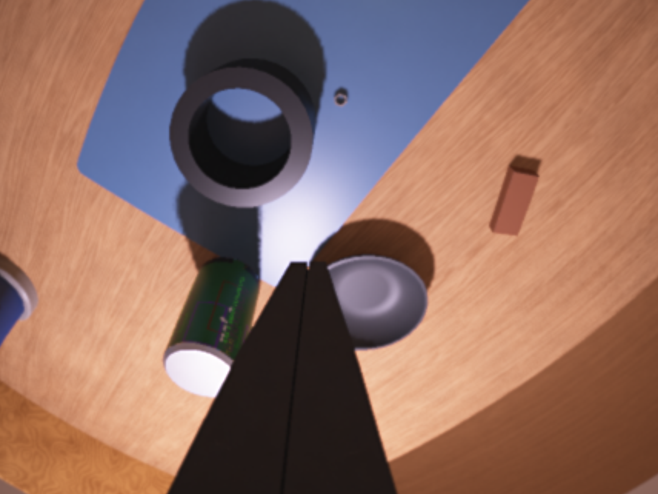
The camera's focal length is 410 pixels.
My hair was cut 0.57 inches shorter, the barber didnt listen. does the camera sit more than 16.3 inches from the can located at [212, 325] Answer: no
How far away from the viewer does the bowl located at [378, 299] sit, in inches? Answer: I'd estimate 16.3 inches.
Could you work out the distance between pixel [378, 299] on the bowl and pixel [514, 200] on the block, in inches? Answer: That's roughly 6.6 inches.
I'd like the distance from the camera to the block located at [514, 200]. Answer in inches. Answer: Roughly 13.3 inches.
